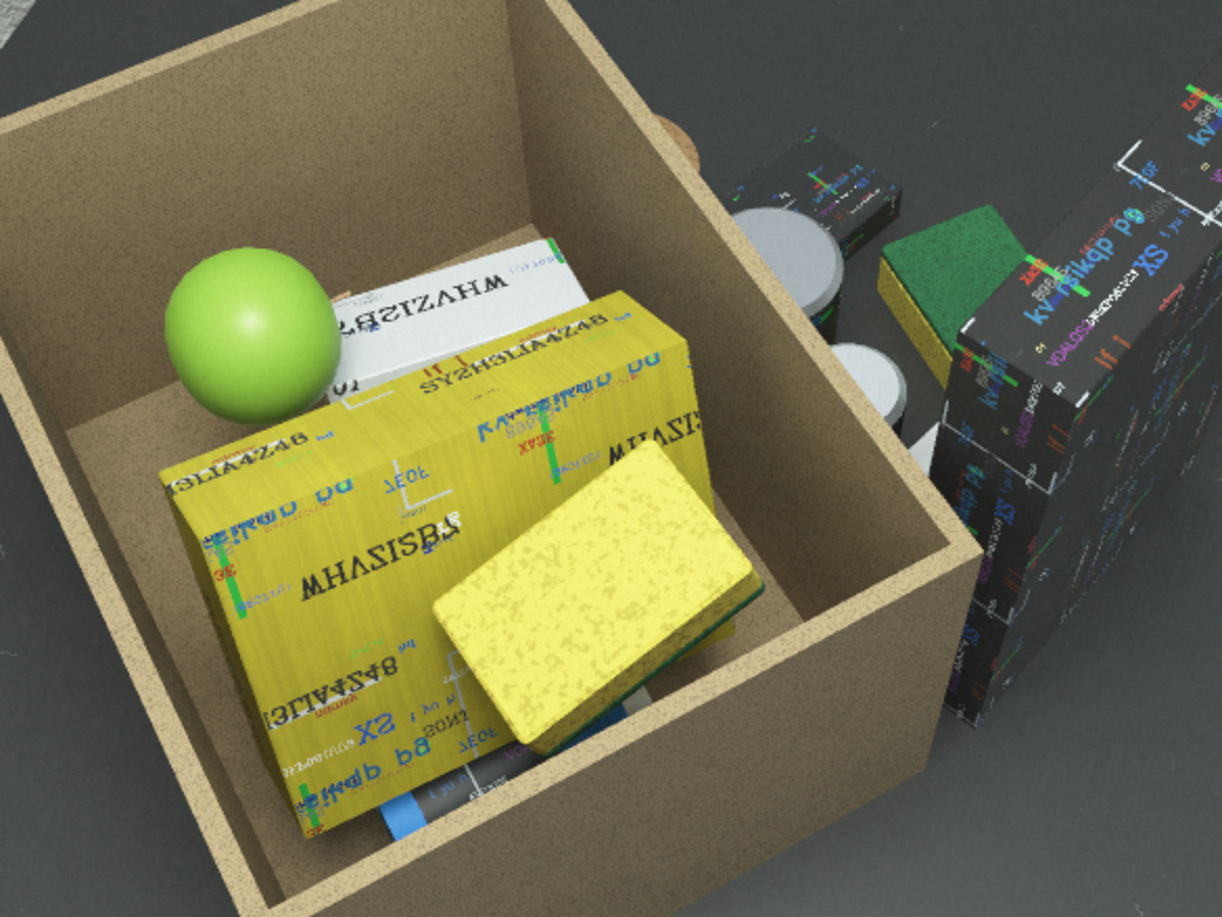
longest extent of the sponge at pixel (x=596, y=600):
11.4 centimeters
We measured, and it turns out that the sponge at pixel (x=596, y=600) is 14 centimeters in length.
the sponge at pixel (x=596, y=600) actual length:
14 centimeters
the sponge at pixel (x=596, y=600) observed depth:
90.6 centimeters
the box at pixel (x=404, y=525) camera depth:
91.8 centimeters
